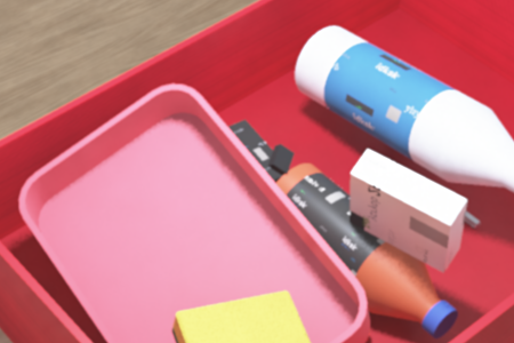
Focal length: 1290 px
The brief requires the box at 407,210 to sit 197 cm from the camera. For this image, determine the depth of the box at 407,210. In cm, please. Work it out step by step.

Actual size ≈ 10.0 cm
Opposite edges: (351, 183), (461, 239)
Apparent size = √((461 − 351)² + (239 − 183)²) = 123 px
Depth = focal length × actual size / apparent size = 1290 × 10.0 / 123 = 104.9 cm
